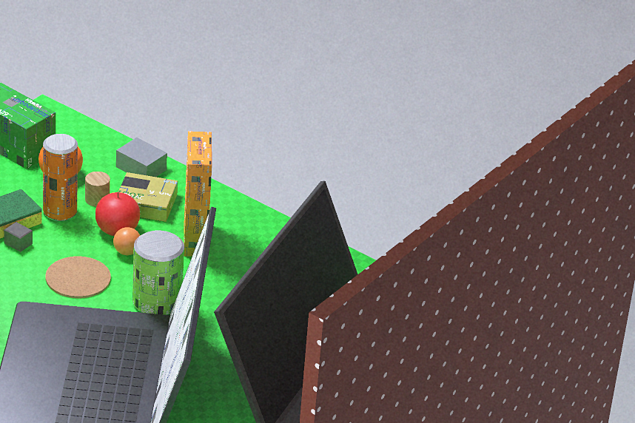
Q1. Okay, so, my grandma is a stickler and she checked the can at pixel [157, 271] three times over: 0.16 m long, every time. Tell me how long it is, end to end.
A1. 0.16 m

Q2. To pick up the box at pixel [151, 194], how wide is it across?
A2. Approximately 0.1 m

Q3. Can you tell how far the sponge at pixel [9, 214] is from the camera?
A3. Approximately 4.98 m

